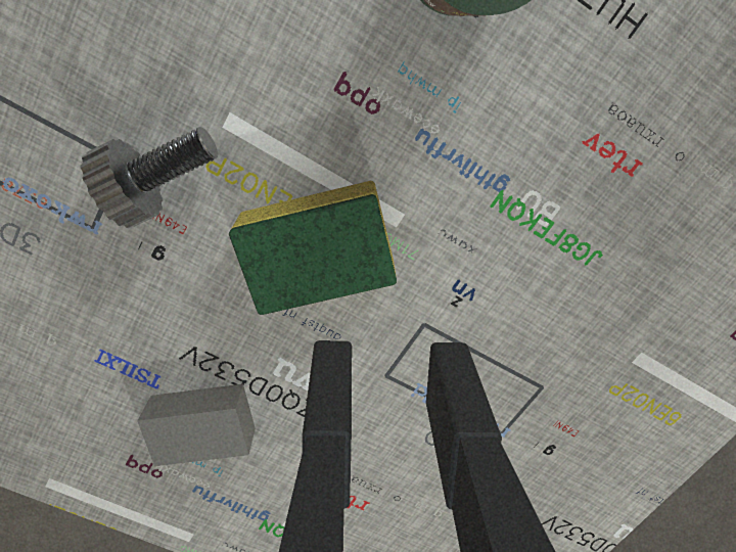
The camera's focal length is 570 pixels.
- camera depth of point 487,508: 8.4 cm
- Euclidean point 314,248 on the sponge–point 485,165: 11.8 cm
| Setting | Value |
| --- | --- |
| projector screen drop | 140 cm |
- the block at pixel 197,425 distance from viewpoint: 39.3 cm
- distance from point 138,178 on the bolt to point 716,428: 45.2 cm
